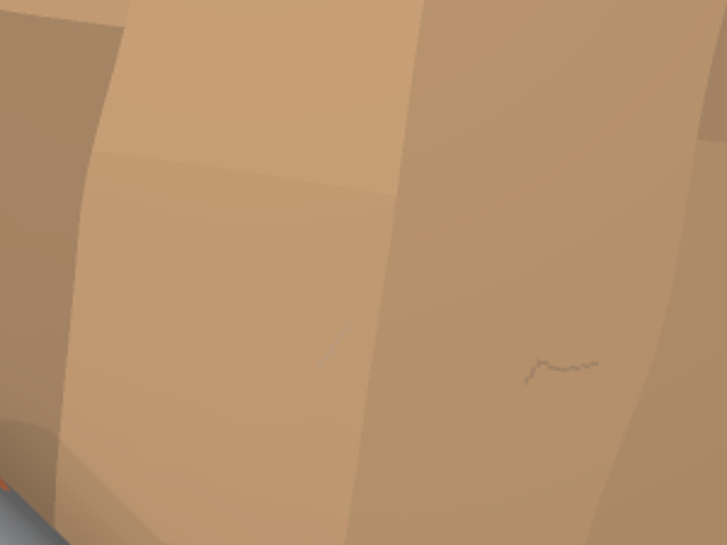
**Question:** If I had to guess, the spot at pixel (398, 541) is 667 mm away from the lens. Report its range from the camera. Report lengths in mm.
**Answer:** 161 mm or so.

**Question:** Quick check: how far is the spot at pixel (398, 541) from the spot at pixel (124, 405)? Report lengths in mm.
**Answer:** ~35 mm

